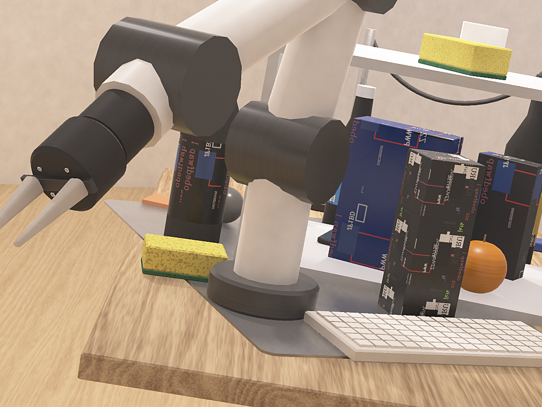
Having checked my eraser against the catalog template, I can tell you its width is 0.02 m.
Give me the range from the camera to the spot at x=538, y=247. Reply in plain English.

Looks like 2.06 m.

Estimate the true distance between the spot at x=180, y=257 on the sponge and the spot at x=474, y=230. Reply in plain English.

Looks like 0.49 m.

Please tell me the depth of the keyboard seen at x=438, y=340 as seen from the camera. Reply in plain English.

Roughly 1.34 m from the viewpoint.

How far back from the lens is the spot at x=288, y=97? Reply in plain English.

It's roughly 1.36 m from the lens.

